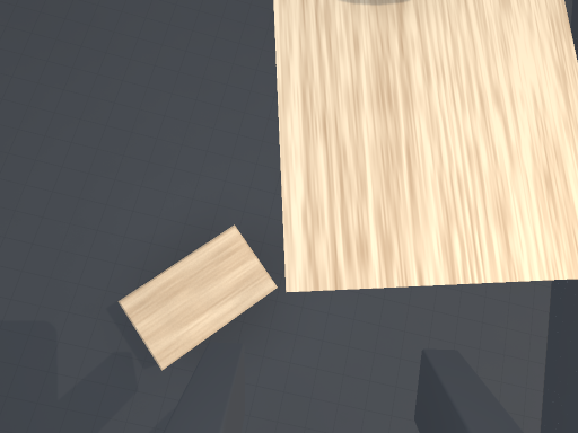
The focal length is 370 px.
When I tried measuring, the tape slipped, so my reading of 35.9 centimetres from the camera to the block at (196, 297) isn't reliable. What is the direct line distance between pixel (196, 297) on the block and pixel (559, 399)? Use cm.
70.5 centimetres

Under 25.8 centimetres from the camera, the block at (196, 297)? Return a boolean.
true

